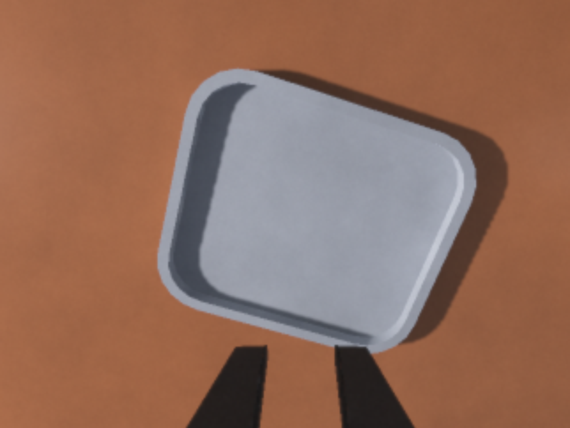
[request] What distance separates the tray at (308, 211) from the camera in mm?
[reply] 210 mm
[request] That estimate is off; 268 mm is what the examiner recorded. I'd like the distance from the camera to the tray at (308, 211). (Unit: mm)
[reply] 268 mm
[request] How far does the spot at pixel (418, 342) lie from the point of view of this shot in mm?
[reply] 295 mm
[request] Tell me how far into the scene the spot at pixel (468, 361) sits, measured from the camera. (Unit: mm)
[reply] 297 mm
